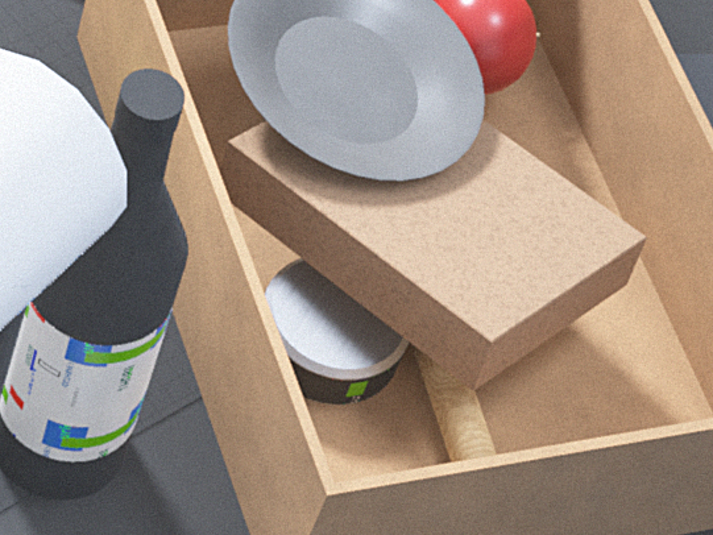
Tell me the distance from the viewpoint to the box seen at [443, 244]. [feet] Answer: approximately 4.8 feet
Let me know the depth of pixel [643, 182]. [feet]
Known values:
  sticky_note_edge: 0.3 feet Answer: approximately 5.3 feet
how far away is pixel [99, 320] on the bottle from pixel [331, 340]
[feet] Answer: approximately 0.7 feet
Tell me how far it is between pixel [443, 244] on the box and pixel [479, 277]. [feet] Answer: approximately 0.1 feet
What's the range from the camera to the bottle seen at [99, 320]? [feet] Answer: approximately 4.3 feet
